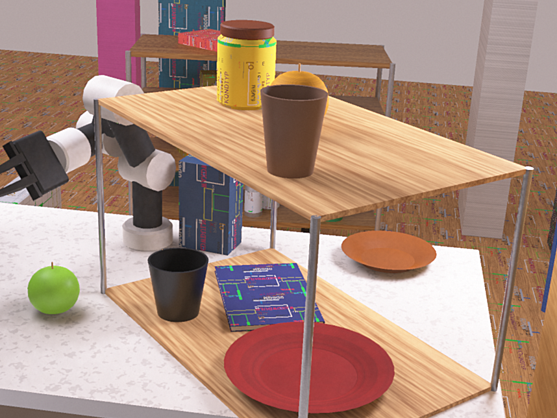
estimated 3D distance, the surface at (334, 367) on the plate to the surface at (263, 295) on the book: 0.207 metres
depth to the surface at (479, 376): 1.088 metres
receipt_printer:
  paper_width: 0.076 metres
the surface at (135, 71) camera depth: 4.084 metres
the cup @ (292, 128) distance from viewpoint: 0.869 metres
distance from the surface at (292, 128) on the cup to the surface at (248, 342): 0.357 metres
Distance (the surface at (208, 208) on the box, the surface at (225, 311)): 0.234 metres
